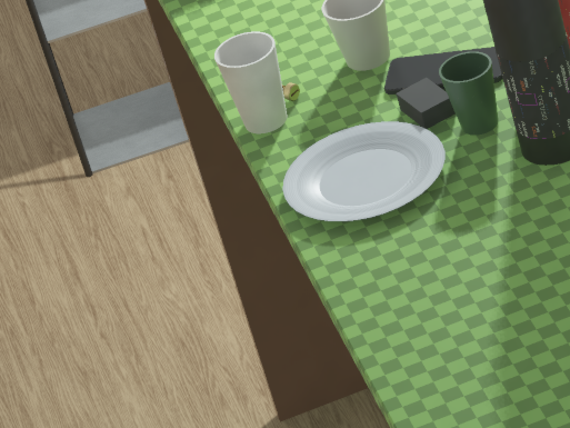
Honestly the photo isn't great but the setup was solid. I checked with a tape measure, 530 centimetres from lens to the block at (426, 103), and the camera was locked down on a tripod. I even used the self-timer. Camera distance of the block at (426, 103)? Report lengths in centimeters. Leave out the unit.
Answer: 530
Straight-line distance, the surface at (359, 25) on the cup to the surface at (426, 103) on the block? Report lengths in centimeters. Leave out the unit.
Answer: 20
